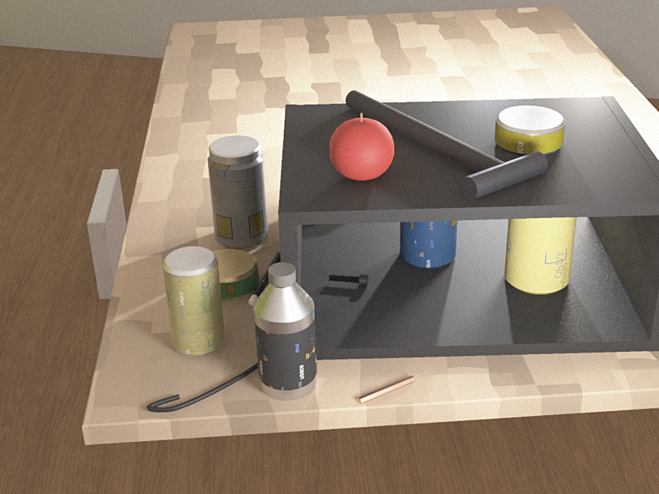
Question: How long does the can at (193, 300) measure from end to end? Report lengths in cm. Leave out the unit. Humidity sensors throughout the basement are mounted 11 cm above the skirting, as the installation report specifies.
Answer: 13.3

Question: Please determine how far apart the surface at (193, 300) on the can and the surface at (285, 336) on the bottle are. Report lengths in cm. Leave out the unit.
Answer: 14.2

